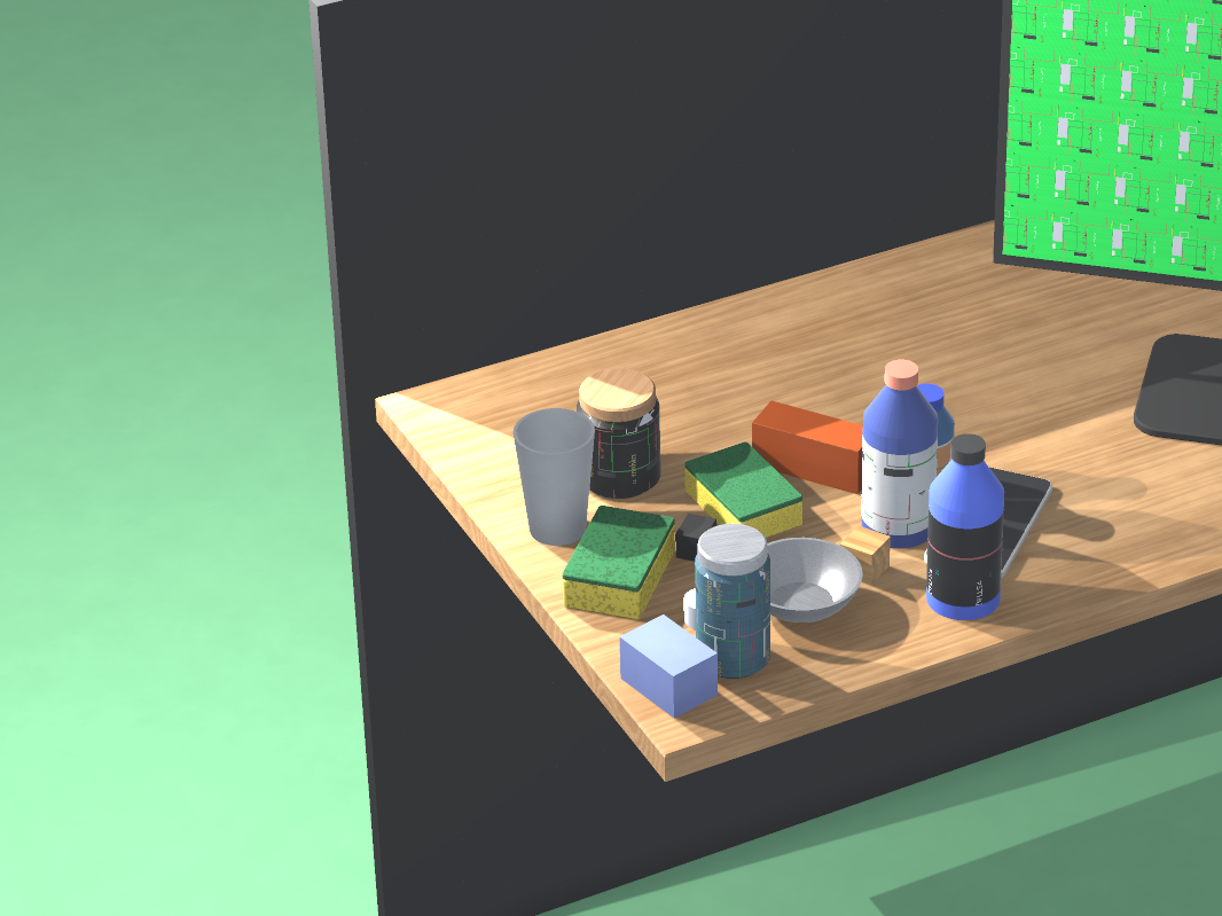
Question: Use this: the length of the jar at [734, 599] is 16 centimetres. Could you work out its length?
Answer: 16 centimetres end to end.

